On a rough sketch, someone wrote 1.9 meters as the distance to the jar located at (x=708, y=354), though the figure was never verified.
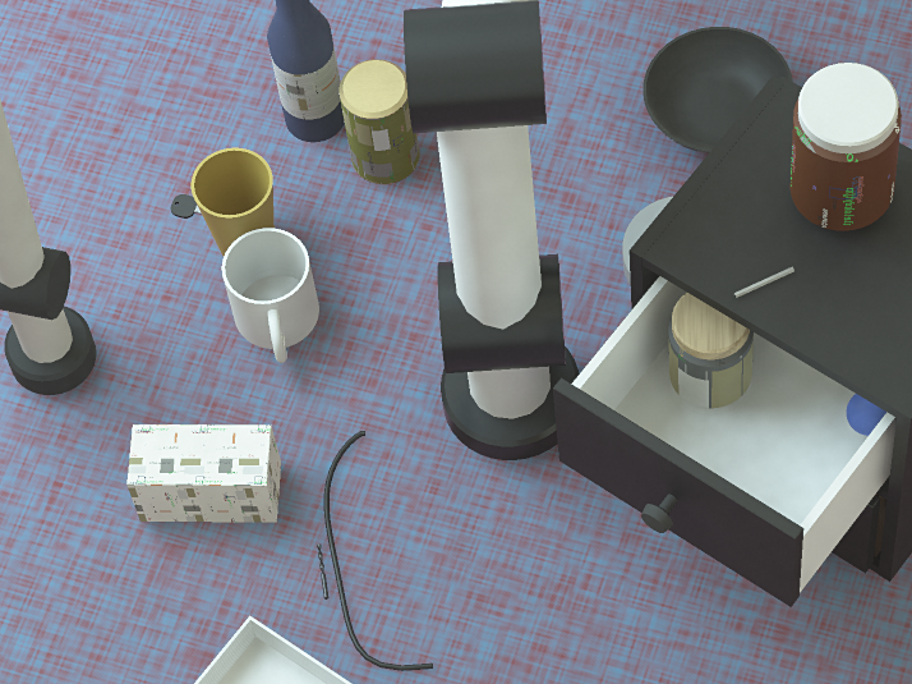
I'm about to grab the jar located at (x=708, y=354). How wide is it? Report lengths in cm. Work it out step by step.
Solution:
Distance from the camera ~ 258.3 cm
Edges: (669, 350), (752, 350)
Span in pixels = 752 - 669 = 83 px
Focal length ~ 3100 px
Physical span = distance from the camera * span in pixels / focal length = 258.3 * 83 / 3100 = 6.9 cm
